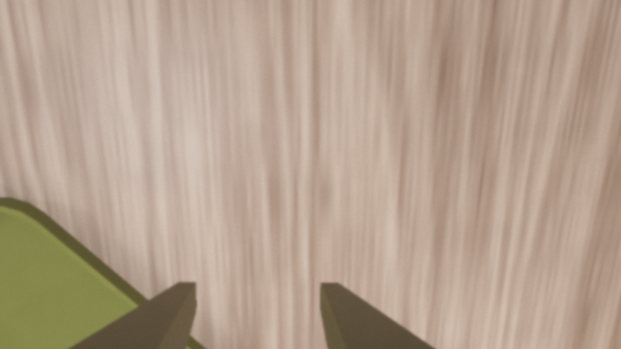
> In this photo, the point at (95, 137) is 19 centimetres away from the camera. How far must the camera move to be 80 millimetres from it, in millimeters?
110 millimetres
